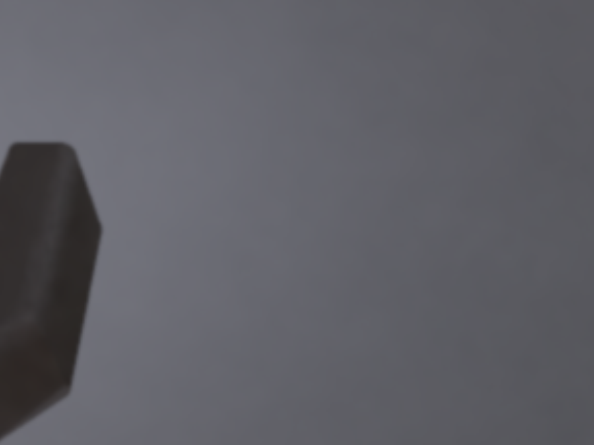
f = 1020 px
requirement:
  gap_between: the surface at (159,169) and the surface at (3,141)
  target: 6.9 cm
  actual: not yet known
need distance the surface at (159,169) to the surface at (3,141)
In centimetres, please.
roughly 5.9 centimeters
